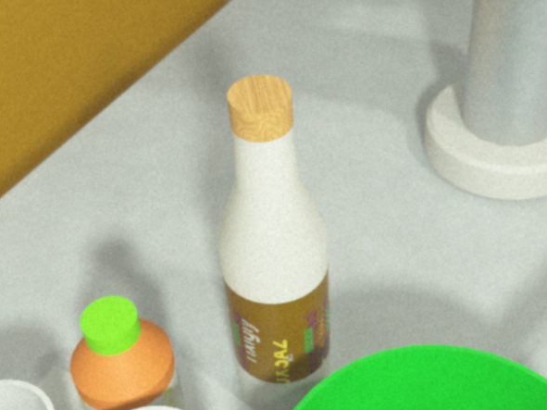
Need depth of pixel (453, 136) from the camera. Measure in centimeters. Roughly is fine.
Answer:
Approx. 66 cm
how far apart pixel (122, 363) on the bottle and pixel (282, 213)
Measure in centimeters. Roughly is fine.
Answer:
Approx. 12 cm
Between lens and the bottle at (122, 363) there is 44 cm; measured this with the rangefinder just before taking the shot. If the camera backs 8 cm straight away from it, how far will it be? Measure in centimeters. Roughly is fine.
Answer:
52 cm
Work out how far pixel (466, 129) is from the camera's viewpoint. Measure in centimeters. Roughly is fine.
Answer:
Approx. 66 cm
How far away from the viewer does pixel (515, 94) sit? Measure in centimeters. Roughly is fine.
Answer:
Approx. 61 cm
